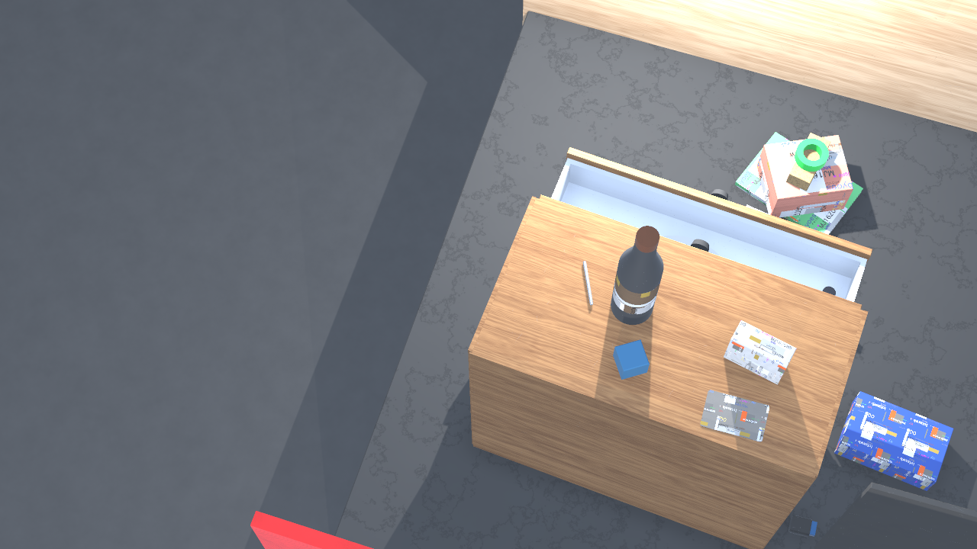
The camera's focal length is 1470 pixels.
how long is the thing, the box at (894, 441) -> 0.17 m
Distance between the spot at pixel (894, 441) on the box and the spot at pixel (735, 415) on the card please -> 0.52 m
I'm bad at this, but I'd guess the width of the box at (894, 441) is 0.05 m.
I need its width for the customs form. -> 0.11 m
